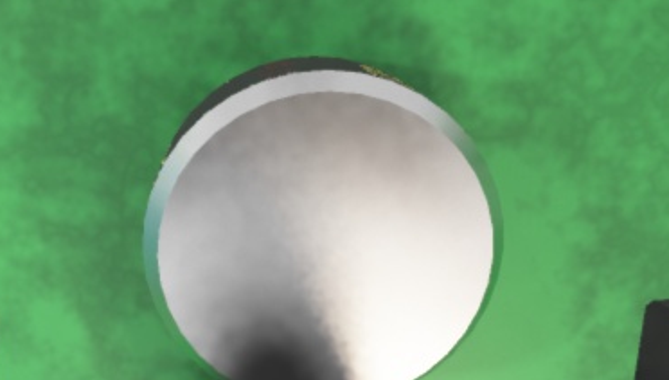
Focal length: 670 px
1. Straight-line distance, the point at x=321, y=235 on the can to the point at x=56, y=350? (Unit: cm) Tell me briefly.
Approximately 9.5 centimeters.
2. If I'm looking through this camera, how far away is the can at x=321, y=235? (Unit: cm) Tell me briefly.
Roughly 15.6 centimeters.
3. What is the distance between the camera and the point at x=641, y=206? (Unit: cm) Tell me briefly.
Approximately 20.4 centimeters.
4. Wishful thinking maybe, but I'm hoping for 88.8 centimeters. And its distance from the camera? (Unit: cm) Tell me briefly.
Maybe 20.4 centimeters.
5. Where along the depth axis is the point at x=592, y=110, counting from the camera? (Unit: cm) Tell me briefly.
Around 19.3 centimeters.
